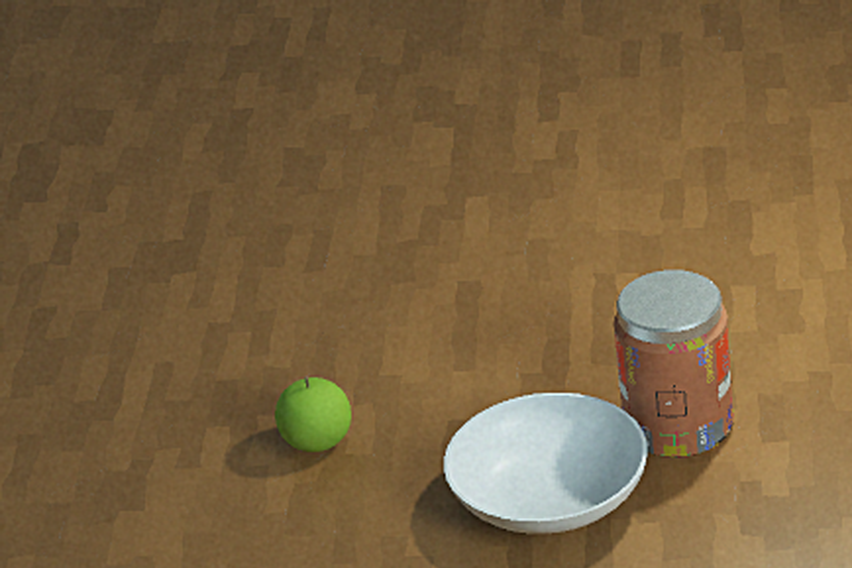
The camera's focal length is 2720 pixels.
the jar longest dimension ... 0.15 meters.
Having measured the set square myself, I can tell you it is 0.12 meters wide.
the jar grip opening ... 0.09 meters.
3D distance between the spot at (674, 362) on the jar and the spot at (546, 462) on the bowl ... 0.14 meters.
